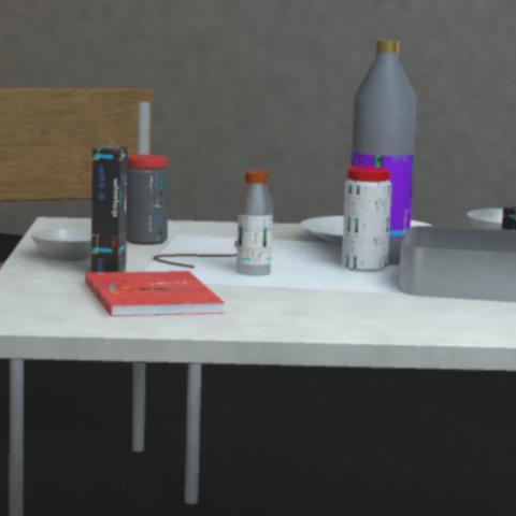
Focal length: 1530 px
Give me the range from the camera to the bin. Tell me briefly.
Estimated at 1.92m.
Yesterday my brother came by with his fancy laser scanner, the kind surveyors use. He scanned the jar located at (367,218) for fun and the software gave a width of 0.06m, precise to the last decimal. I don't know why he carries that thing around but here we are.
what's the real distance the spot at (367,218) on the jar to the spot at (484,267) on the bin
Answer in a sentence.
I get 0.21m.
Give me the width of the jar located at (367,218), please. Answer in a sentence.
The stated value is 0.06m.
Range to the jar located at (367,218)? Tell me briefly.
Depth: 2.03m.
